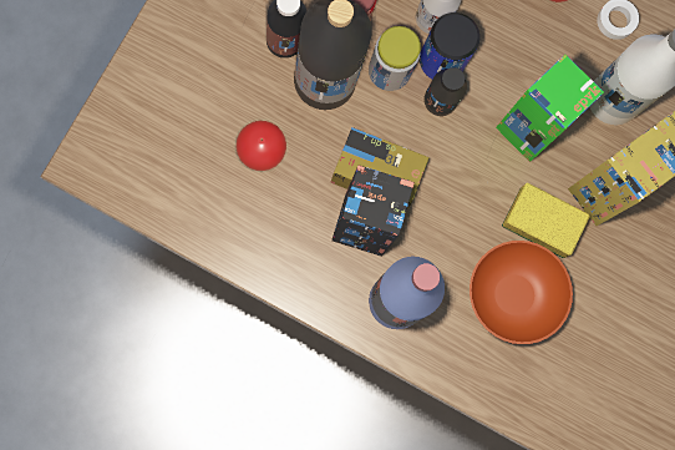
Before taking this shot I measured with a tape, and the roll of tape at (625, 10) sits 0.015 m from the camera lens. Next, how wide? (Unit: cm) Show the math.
0.015 m can't be right, so I'll go by the picture.
Distance ≈ 183.9 cm
Edge pixels: (603, 33), (631, 5)
Apparent size = sqrt((631 - 603)^2 + (33 - 5)^2) = 40 px
Focal length ≈ 1300 px
Actual size = distance * apparent size / focal length = 183.9 * 40 / 1300 = 5.7 cm
